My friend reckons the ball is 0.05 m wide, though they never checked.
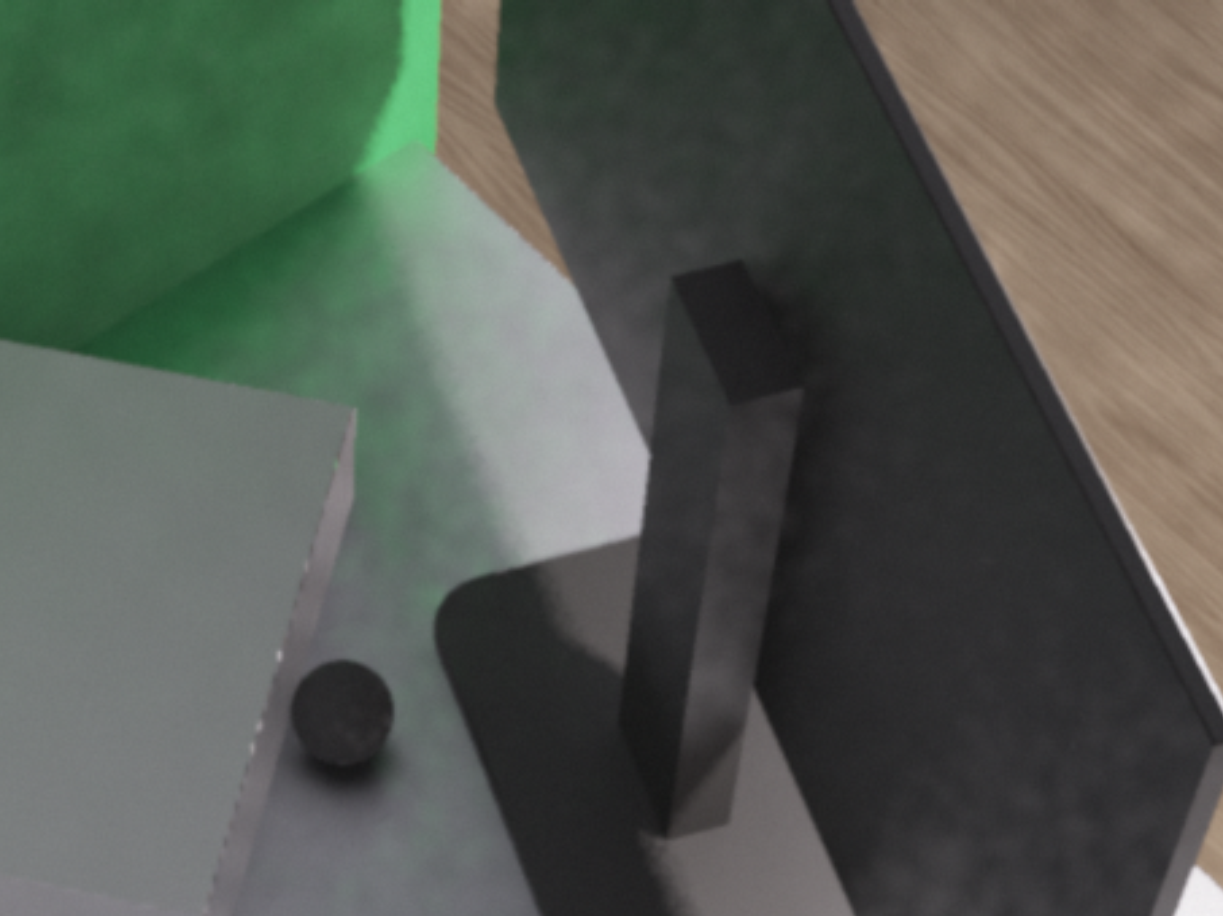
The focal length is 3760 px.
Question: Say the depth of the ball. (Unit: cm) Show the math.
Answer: Physical size ≈ 3.8 cm
Edge pixels: (307, 676), (377, 746)
Size in pixels = √((377 - 307)² + (746 - 676)²) = 99 px
Distance from the camera = focal length · physical size / size in pixels = 3760 · 3.8 / 99 = 144.3 cm
